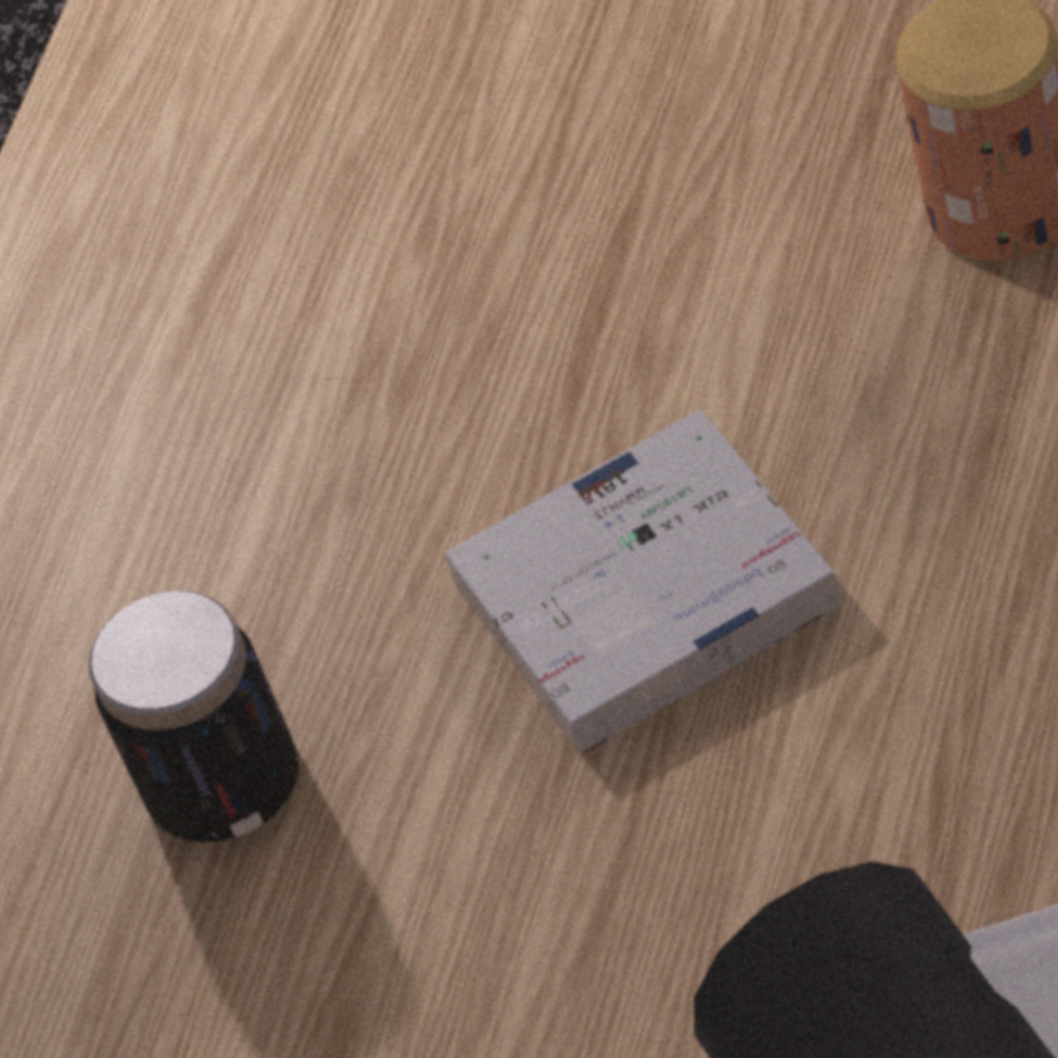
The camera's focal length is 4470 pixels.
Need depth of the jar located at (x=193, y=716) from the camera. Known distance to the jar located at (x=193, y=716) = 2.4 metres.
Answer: 2.4 metres.
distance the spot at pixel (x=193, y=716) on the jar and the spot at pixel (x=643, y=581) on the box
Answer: Around 0.27 metres.
